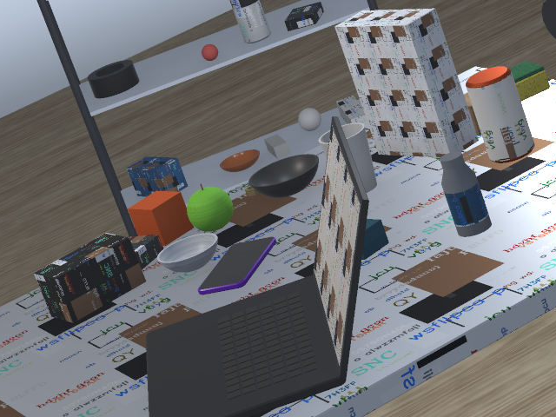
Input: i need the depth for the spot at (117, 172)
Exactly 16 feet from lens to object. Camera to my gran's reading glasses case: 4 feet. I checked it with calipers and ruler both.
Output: 16 feet
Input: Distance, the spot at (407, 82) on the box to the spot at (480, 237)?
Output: 1 foot
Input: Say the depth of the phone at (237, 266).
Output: 7 feet
